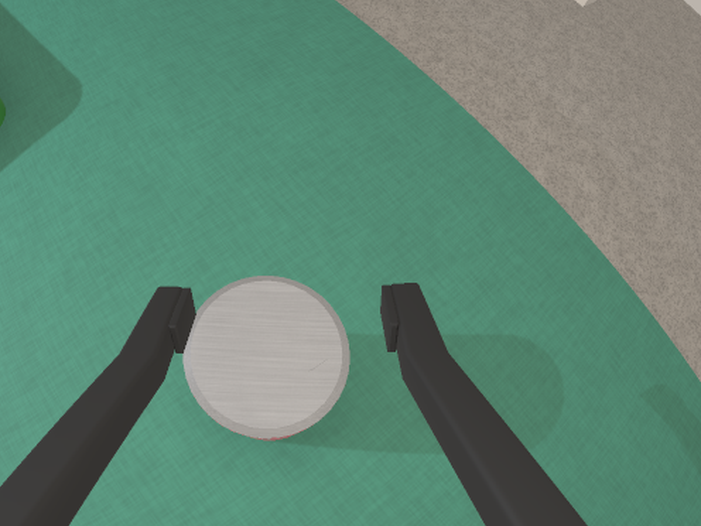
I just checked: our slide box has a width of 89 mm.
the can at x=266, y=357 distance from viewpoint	194 mm
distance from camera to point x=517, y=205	383 mm
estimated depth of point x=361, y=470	283 mm
